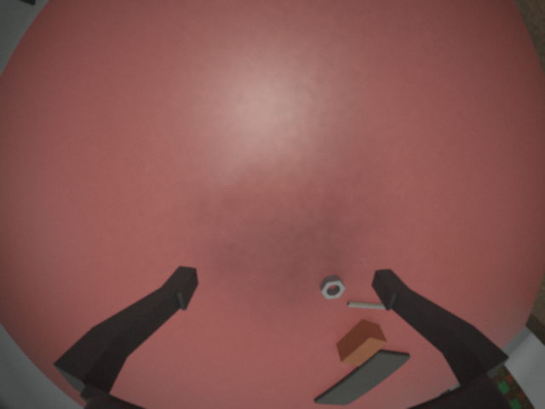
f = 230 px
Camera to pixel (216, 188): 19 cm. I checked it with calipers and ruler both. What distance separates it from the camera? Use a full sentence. Pixel (216, 188) is at a depth of 19 cm.
